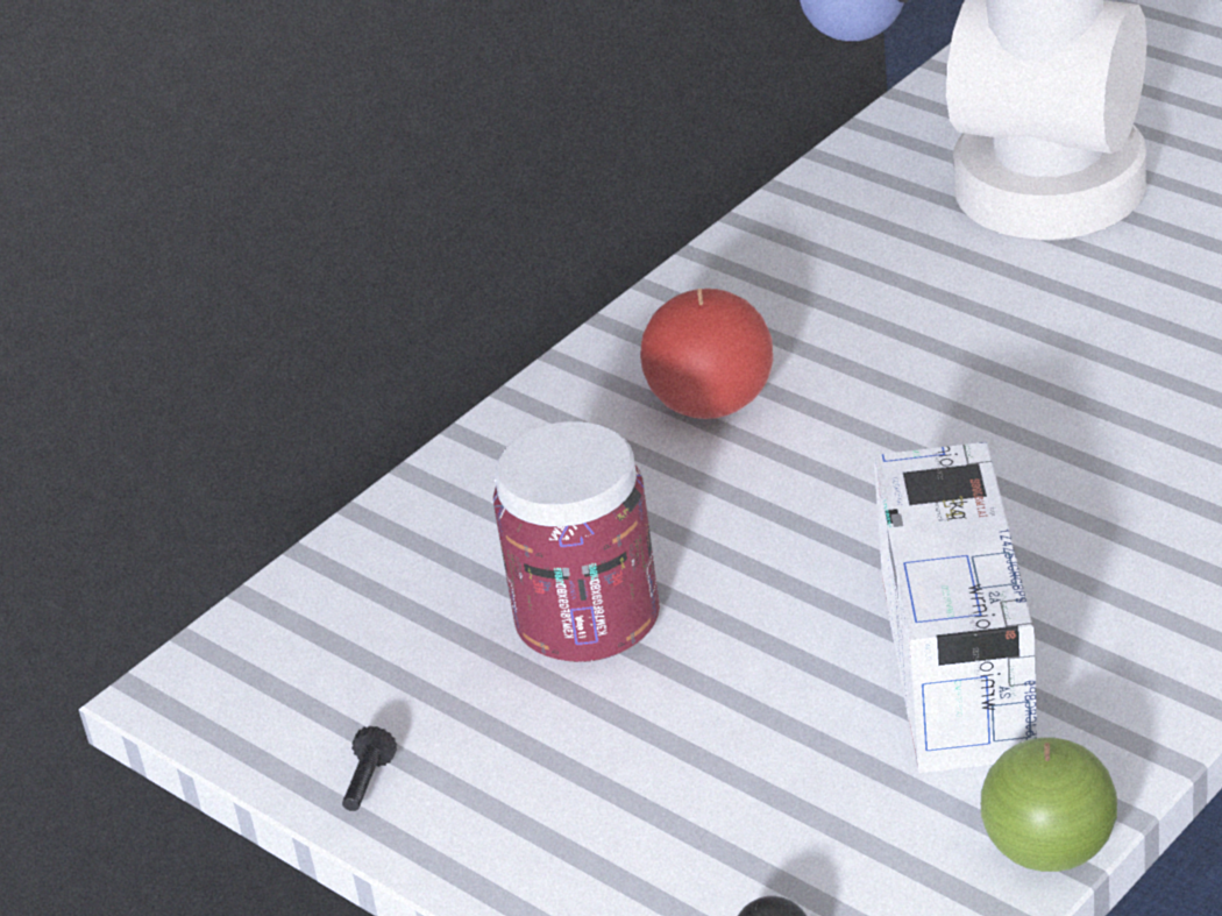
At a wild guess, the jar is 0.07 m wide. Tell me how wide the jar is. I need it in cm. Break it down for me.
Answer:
Depth ≈ 158.4 cm
Endpoints: (502, 552), (649, 531)
Span in pixels = √((649 - 502)² + (552 - 531)²) = 148 px
Focal length ≈ 2890 px
Actual span = depth · span in pixels / focal length = 158.4 · 148 / 2890 = 8.1 cm
